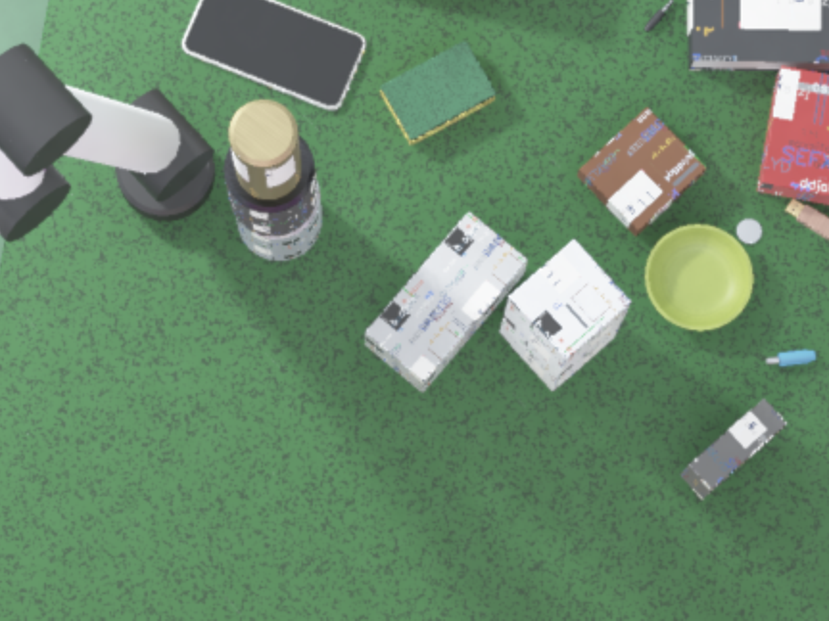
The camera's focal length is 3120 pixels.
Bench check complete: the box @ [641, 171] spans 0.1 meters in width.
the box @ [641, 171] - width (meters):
0.1
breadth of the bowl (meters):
0.11
